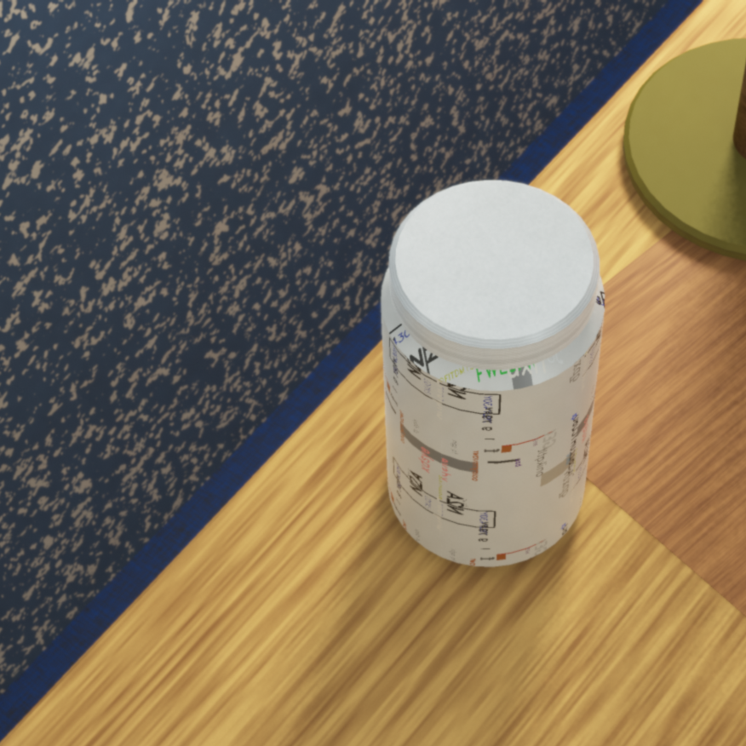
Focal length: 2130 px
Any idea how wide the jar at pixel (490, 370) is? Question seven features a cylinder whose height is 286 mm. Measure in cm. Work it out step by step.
Distance ≈ 66.1 cm
Edges: (383, 373), (597, 373)
Span in pixels = 597 - 383 = 214 px
Actual span = distance · span in pixels / focal length = 66.1 · 214 / 2130 = 6.6 cm
